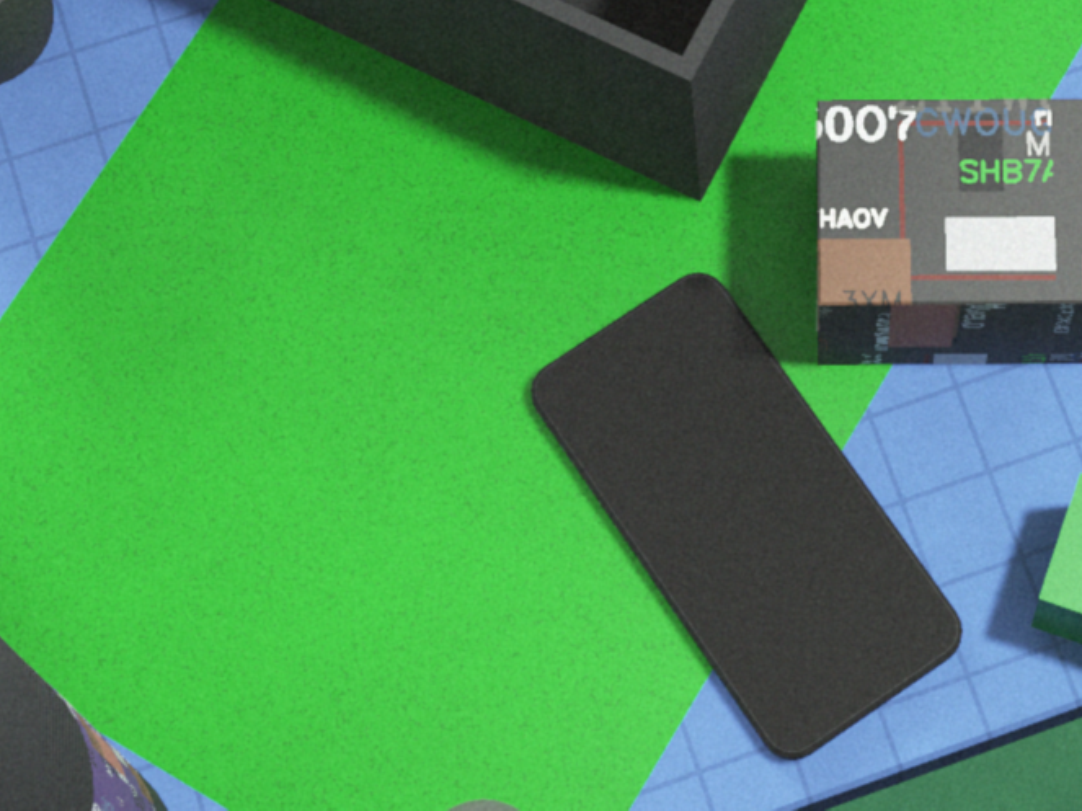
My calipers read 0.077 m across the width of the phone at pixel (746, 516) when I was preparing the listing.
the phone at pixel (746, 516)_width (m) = 0.077
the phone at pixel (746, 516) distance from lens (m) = 1.195
